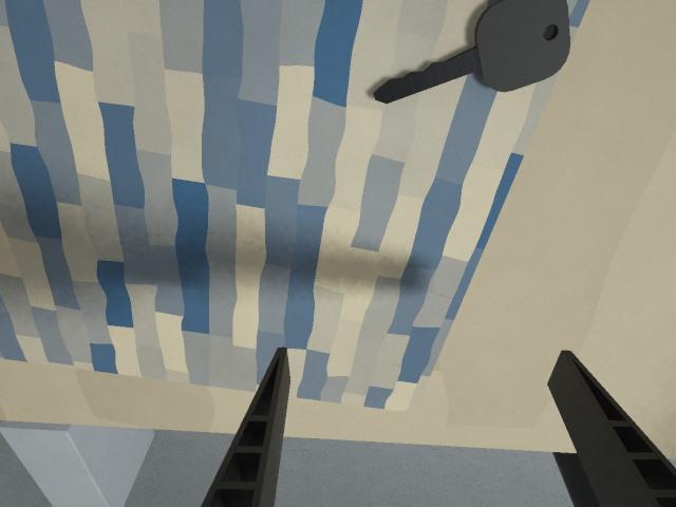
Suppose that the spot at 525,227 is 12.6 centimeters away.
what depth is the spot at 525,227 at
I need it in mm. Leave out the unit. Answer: 126
